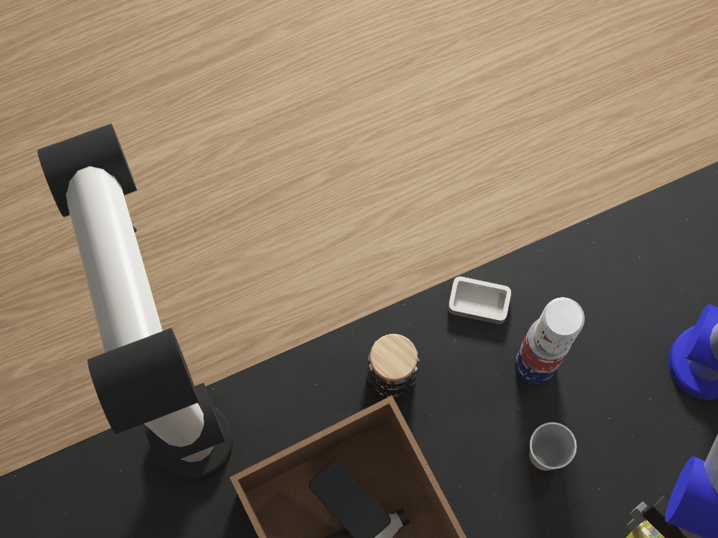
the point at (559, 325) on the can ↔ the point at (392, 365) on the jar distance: 0.3 metres
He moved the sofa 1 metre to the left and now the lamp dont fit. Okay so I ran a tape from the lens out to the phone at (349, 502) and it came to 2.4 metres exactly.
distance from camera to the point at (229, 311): 3.6 metres
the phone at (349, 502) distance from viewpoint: 2.4 metres
